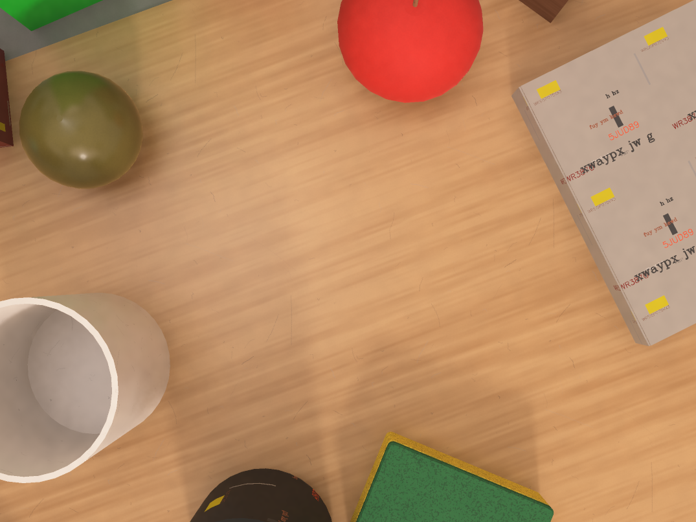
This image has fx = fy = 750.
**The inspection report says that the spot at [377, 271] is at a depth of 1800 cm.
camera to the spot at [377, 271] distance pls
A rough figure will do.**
I think there's been a mix-up: it looks like 46 cm, not 1800 cm.

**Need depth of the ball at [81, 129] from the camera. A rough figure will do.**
40 cm

